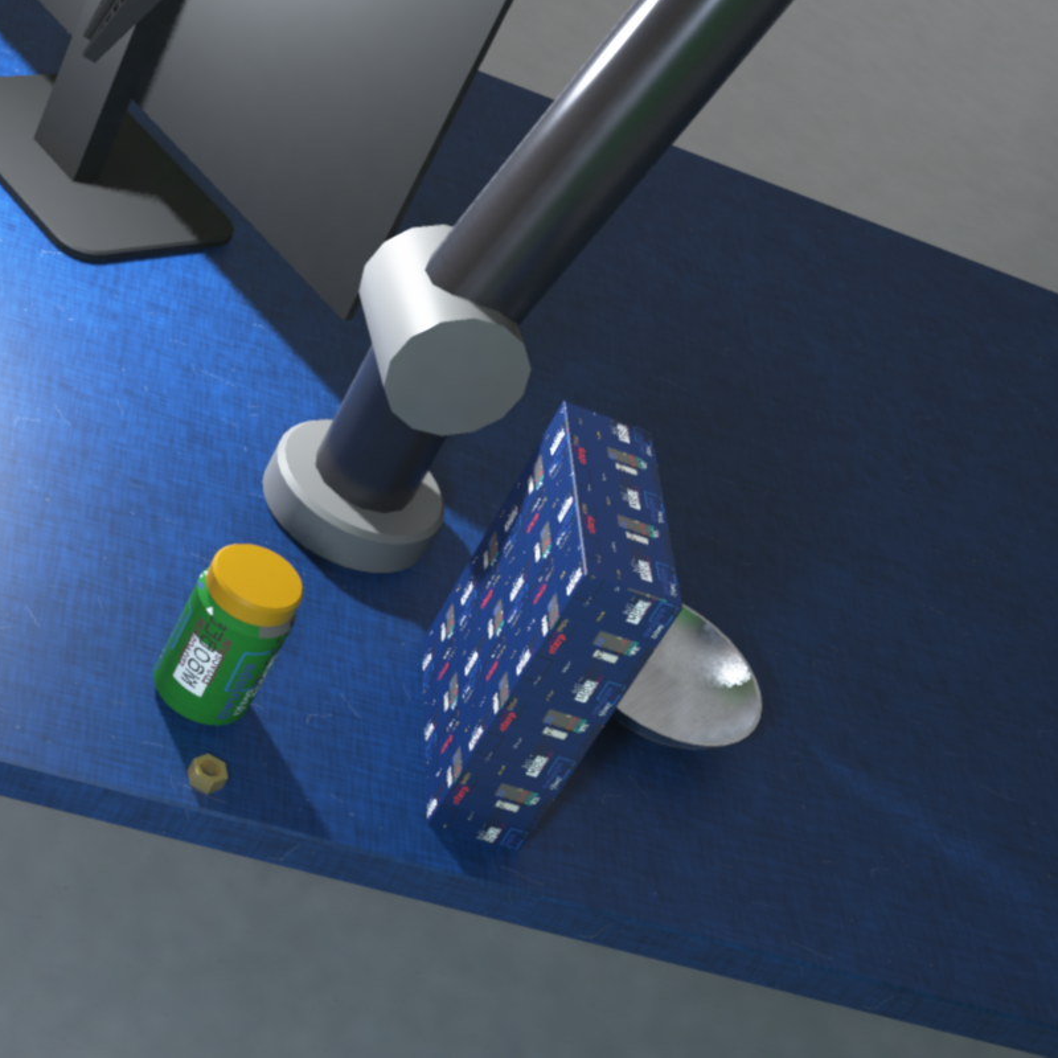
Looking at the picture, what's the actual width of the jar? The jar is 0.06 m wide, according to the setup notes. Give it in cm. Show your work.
True span ≈ 6.0 cm (from the question)
There's nothing to calculate: the width is 6.0 cm.
